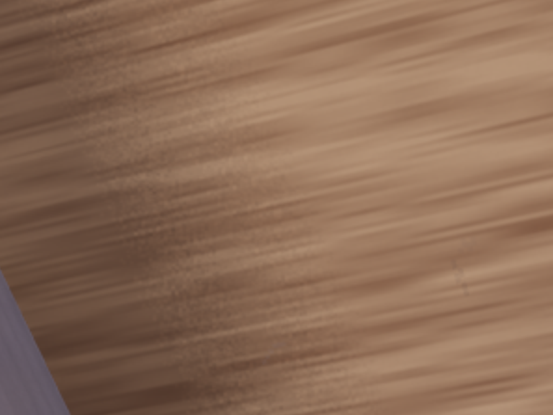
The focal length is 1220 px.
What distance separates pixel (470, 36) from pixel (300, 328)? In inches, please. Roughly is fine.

approx 2 inches

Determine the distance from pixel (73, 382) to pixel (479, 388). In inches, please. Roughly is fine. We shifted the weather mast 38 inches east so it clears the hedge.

Around 2 inches.

